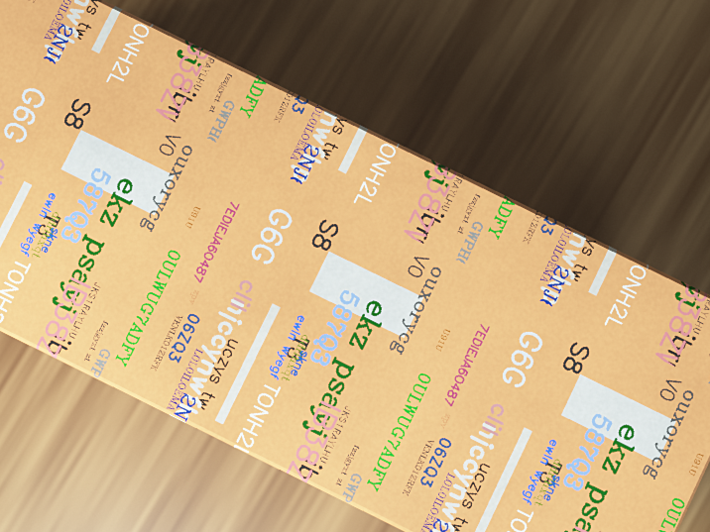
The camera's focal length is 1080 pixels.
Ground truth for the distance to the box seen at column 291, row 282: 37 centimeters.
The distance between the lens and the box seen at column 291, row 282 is 37 centimeters.
